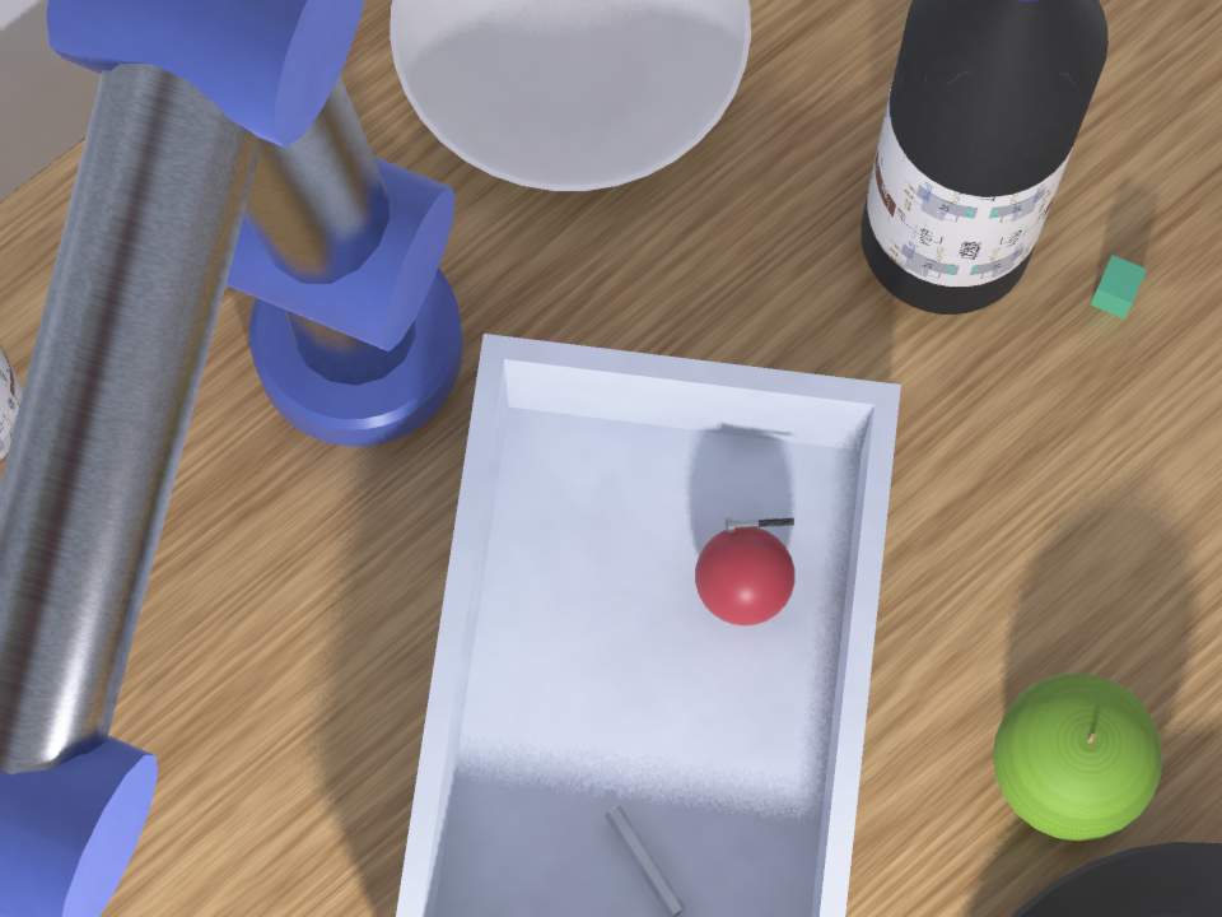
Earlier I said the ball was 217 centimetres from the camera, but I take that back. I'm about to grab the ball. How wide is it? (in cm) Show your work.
Depth ≈ 140.0 cm
Endpoints: (695, 581), (793, 573)
Size in pixels = √((793 − 695)² + (581 − 573)²) = 98 px
Focal length ≈ 2930 px
Actual size = depth × size in pixels ÷ focal length = 140.0 × 98 ÷ 2930 = 4.7 cm
